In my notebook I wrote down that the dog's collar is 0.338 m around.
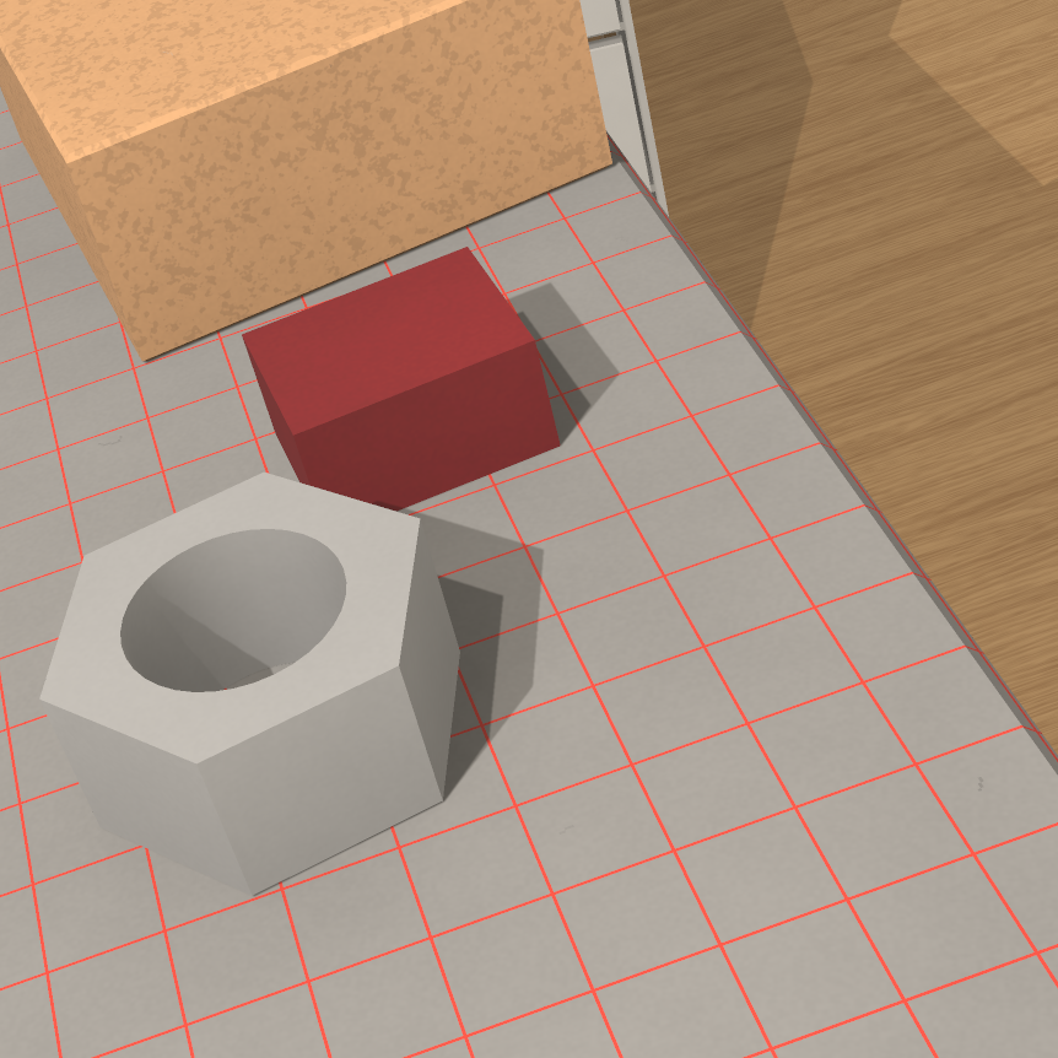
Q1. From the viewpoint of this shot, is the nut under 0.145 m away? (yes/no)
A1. no

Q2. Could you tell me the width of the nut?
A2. 0.044 m

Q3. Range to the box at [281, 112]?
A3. 0.295 m

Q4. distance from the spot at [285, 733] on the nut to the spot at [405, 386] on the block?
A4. 0.058 m

